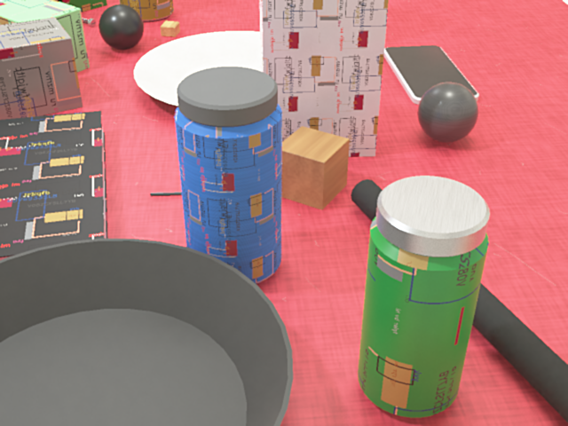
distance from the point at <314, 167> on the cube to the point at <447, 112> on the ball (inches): 6.3
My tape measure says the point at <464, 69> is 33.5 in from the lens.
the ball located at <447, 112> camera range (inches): 26.1
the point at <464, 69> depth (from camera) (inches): 33.5
